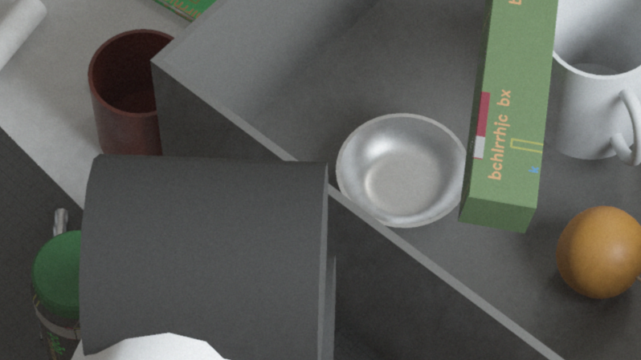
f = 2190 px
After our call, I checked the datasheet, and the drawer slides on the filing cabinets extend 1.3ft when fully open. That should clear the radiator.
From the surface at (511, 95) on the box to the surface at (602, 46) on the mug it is 0.6ft.
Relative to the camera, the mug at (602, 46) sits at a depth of 5.3ft.
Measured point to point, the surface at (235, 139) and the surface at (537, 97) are 0.7ft apart.
